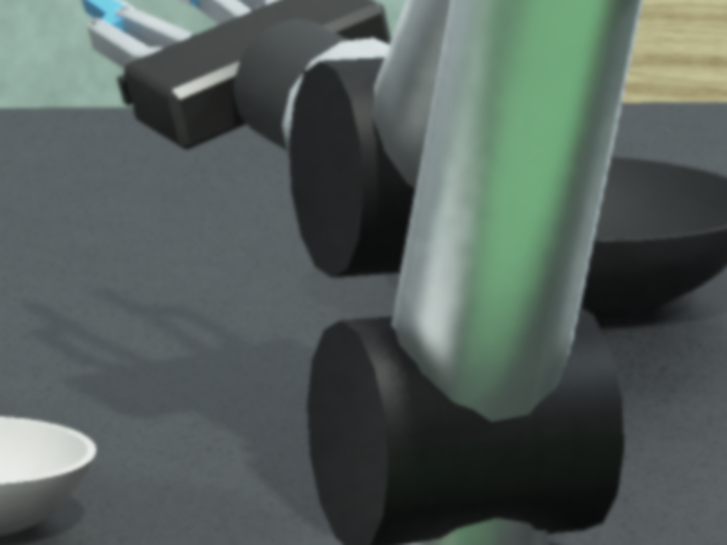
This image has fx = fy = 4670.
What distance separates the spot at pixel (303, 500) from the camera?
2.03 metres from the camera.

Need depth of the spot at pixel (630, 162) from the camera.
Roughly 2.46 metres.

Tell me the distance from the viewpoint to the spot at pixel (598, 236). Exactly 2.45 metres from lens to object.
You said it's 2.45 metres.

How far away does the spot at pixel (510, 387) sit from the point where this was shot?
The depth is 1.76 metres.

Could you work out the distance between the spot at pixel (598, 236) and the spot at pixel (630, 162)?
It comes to 0.04 metres.

